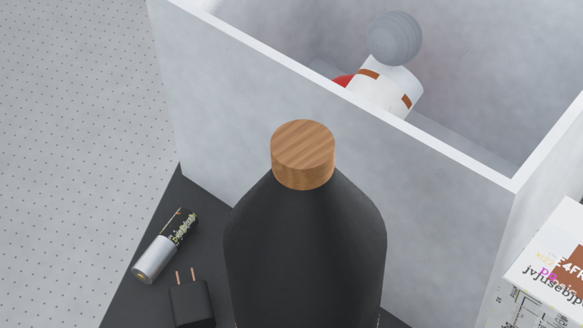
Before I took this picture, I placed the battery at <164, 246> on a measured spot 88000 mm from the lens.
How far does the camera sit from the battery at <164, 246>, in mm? I think there's been a mix-up: it looks like 699 mm, not 88000 mm.
